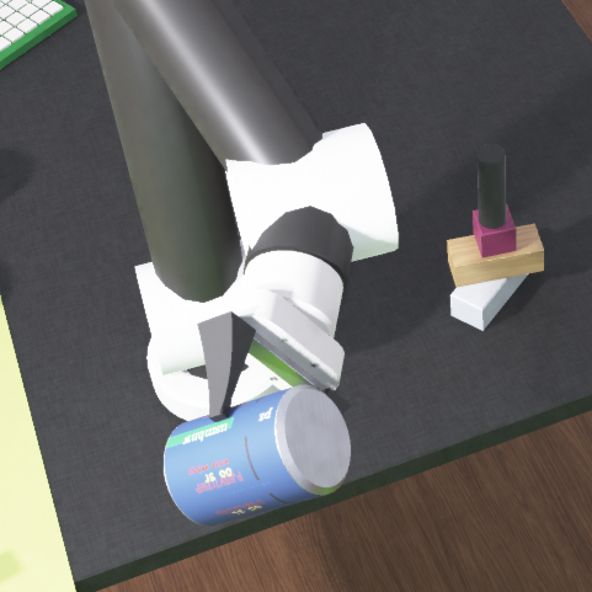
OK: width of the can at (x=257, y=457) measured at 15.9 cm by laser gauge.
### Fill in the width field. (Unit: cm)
15.9 cm

